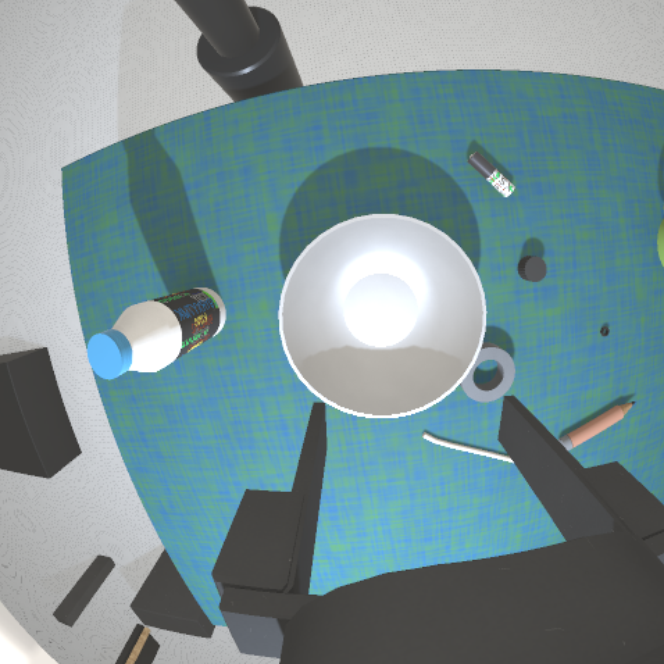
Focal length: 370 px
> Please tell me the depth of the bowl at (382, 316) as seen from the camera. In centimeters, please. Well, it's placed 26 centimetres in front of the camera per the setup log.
26 centimetres
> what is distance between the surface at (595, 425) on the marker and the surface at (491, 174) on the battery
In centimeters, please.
22.9 centimetres
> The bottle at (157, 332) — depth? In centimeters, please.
18.2 centimetres
